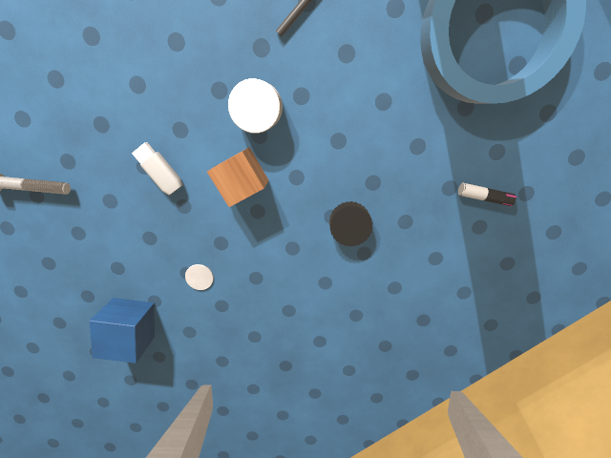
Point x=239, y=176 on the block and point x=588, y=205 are 28.8 centimetres apart.
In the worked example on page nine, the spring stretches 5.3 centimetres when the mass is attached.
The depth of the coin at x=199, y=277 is 33.1 centimetres.
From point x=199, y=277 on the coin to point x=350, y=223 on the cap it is 14.7 centimetres.
